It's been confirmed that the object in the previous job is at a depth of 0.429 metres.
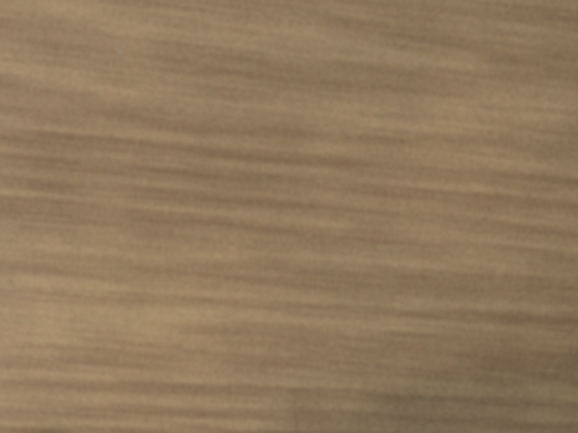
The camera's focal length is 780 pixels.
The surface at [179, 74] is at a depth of 0.166 metres.
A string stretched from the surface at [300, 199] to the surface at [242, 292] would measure 0.025 metres.
